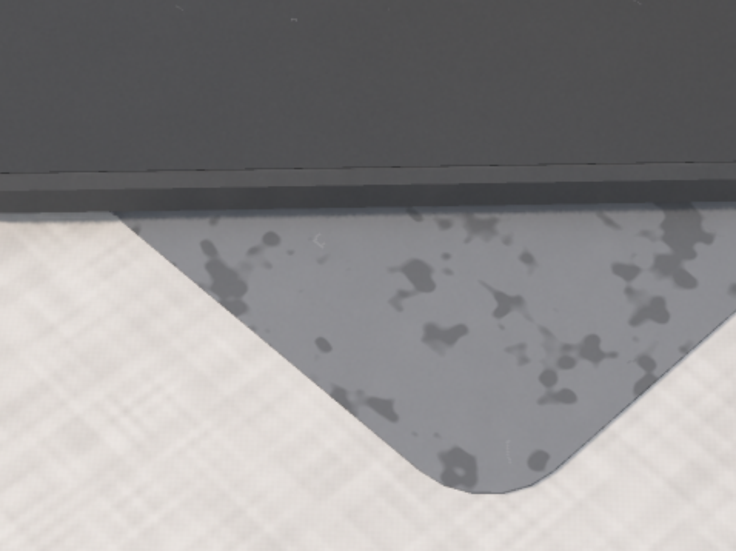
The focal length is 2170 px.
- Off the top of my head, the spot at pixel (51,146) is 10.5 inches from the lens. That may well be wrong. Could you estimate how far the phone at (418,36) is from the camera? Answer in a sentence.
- Relative to the camera, the phone at (418,36) sits at a depth of 13.1 inches.
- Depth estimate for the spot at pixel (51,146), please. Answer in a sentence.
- The distance between the lens and the spot at pixel (51,146) is 12.5 inches.
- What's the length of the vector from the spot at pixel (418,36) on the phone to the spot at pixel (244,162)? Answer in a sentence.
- A straight line from the spot at pixel (418,36) on the phone to the spot at pixel (244,162) would be 1.4 inches long.
